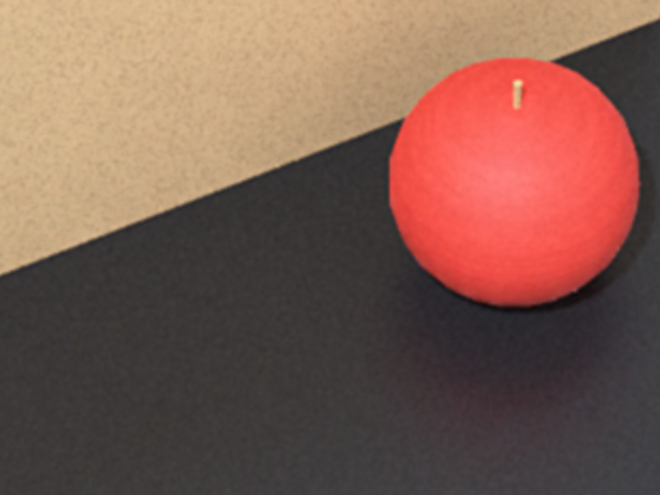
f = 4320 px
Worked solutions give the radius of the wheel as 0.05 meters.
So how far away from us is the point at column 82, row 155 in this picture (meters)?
1.34 meters
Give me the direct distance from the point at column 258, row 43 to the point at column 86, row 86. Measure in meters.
0.06 meters
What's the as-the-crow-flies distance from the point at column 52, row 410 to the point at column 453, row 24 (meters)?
0.18 meters
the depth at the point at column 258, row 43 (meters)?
1.34 meters
